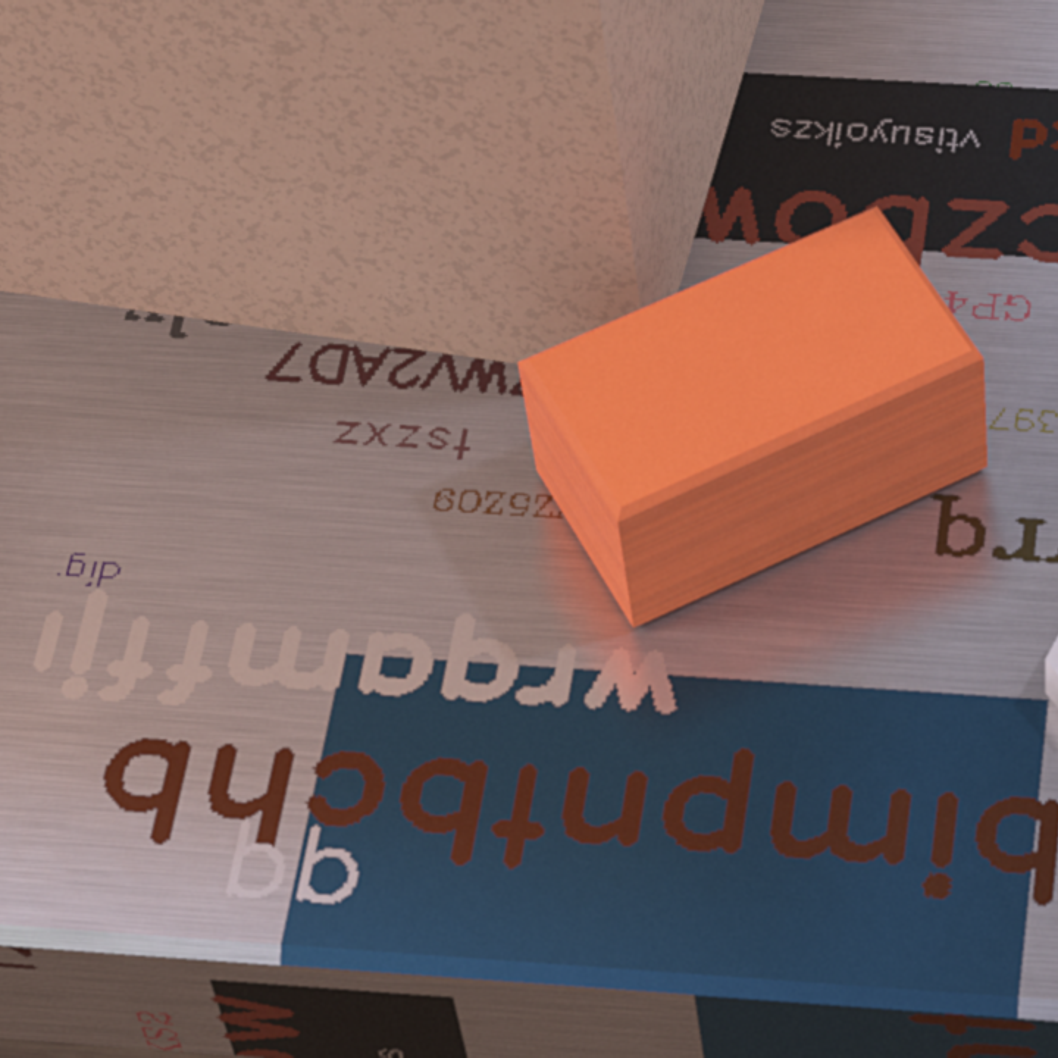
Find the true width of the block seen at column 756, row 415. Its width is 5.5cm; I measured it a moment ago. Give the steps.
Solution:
Physical size = 5.5 cm (from the question)
So the width is 5.5 cm.
